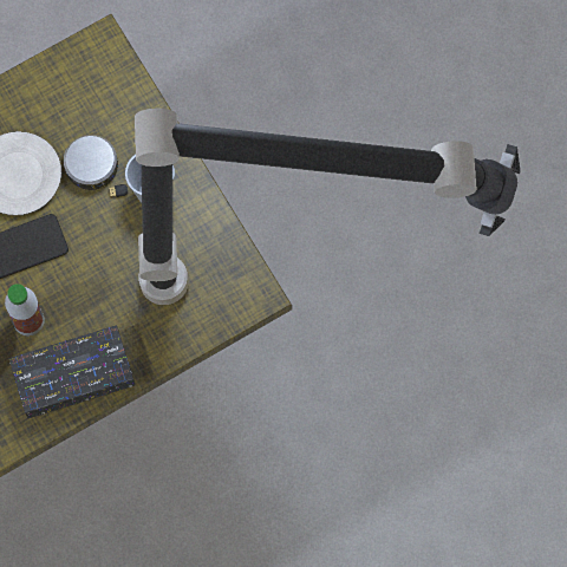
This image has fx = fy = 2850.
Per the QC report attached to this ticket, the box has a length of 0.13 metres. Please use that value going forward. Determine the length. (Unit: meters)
0.13 metres

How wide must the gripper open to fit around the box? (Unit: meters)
approximately 0.07 metres

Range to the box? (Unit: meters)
approximately 3.32 metres

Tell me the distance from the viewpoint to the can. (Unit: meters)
approximately 3.4 metres

